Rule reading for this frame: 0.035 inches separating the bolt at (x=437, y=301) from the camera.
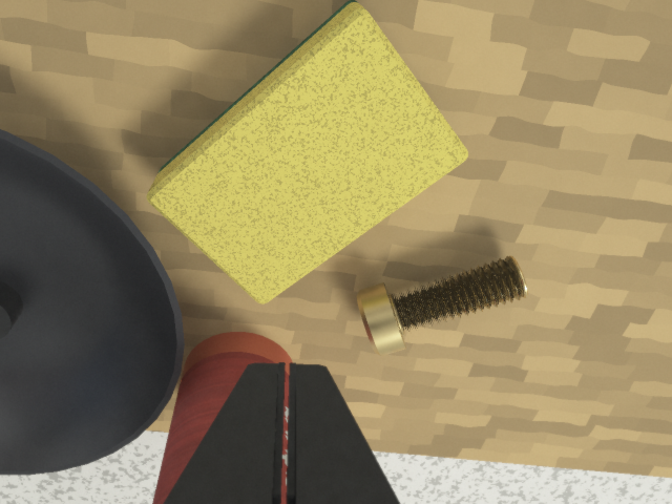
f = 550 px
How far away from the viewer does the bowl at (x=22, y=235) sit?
approx. 8.9 inches

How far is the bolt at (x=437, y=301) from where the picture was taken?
It looks closer to 9.5 inches, so I'd double-check that 0.035 inches.

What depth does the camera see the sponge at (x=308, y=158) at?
approx. 7.7 inches

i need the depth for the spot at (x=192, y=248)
approx. 9.5 inches

